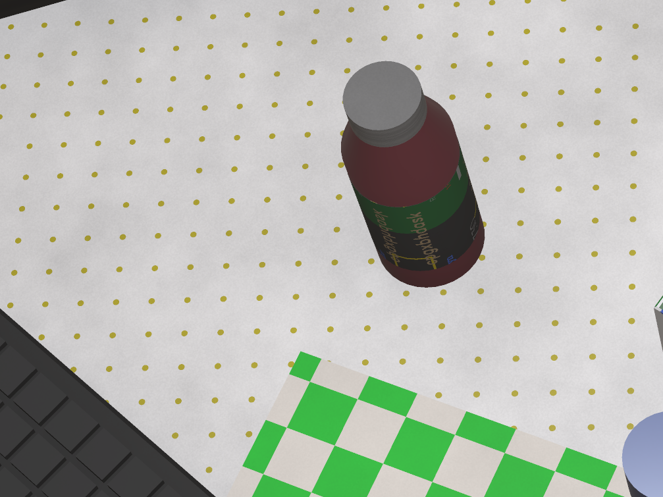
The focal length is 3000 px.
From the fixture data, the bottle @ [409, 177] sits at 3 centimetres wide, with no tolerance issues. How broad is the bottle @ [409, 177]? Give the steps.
Physical size ≈ 3.0 cm (given)
No estimate is needed, so the answer is 3.0 cm.
